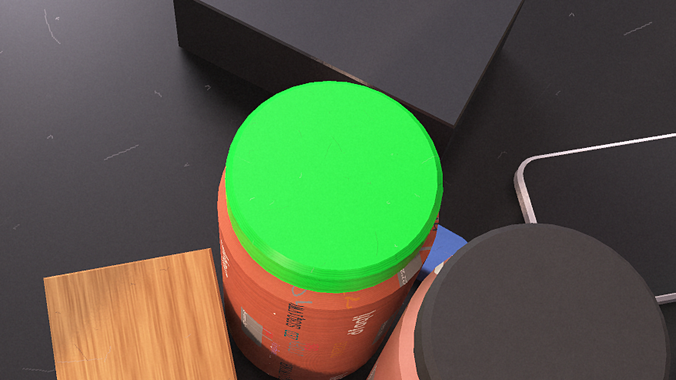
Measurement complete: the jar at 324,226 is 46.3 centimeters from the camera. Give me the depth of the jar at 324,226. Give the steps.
Distance from the camera = 46.3 cm (from the question)
There's nothing to calculate: the depth is 46.3 cm.
